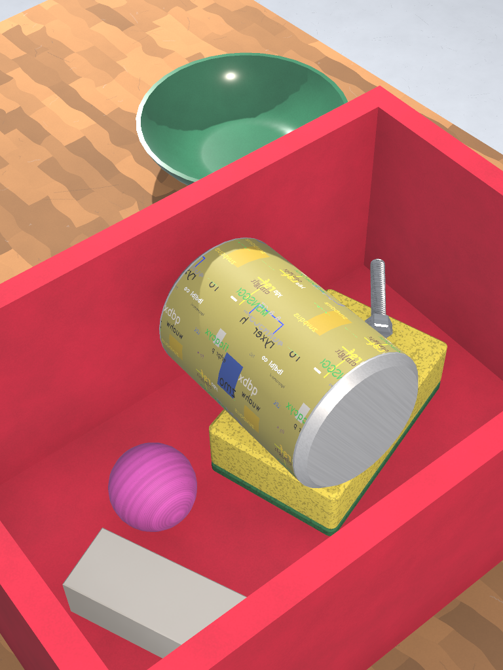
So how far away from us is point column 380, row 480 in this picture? 0.543 m.
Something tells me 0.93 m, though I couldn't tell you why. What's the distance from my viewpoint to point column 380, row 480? 0.543 m.
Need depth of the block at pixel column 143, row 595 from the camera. 0.474 m.
